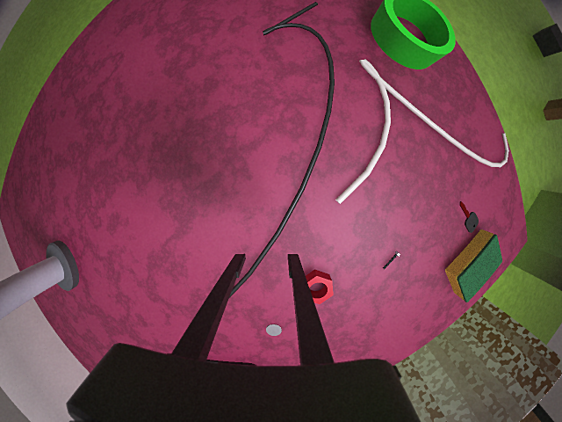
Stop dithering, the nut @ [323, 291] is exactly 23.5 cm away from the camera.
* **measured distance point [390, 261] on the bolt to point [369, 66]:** 22.3 cm
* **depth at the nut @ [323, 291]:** 23.5 cm
